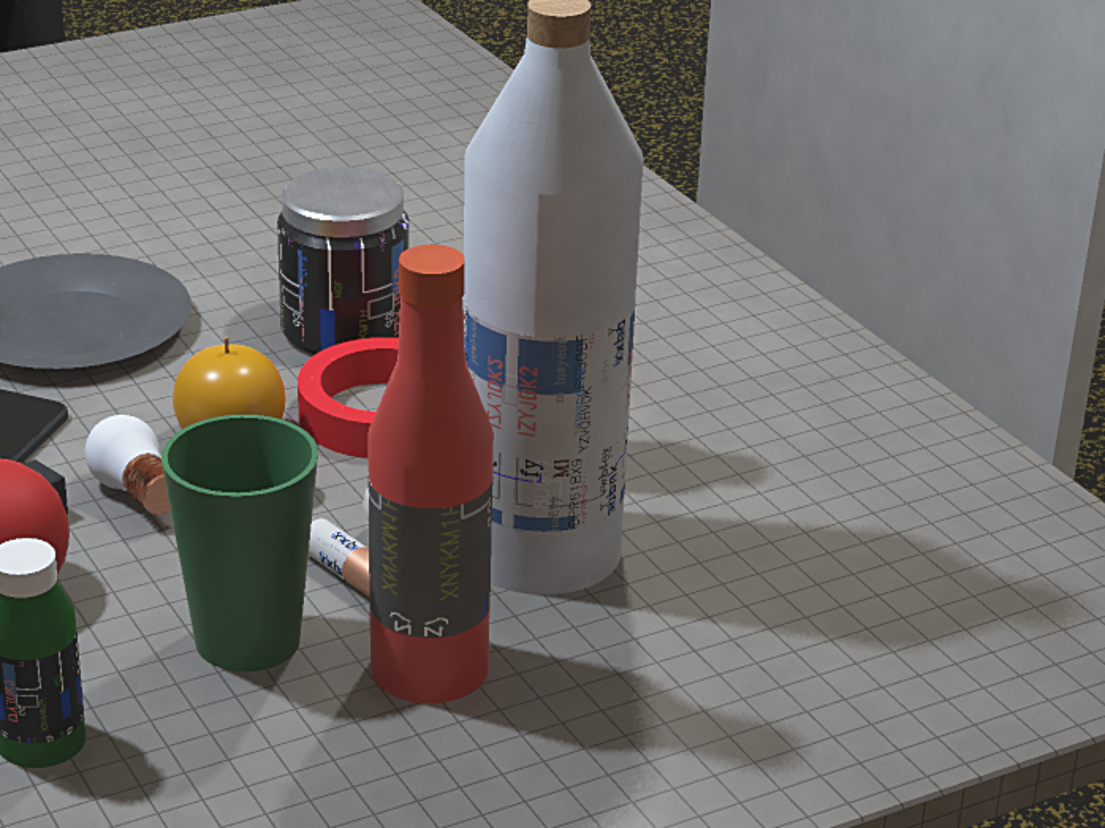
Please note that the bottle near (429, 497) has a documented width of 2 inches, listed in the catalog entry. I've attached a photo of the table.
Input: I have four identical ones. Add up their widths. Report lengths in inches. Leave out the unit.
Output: 8
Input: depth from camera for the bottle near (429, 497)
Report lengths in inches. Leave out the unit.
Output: 40
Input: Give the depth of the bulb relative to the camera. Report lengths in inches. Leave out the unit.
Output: 47
